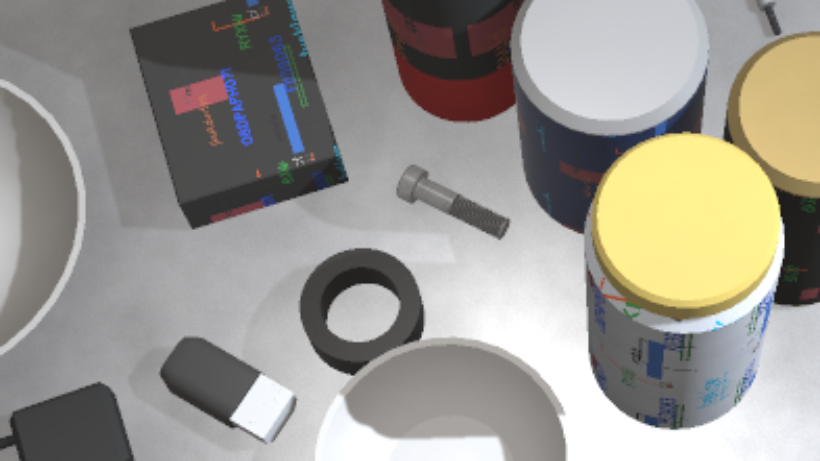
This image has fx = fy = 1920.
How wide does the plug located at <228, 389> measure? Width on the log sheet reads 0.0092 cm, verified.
I think there's been a mix-up: it looks like 2.5 cm, not 0.0092 cm.
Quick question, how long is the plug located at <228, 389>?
~5.4 cm
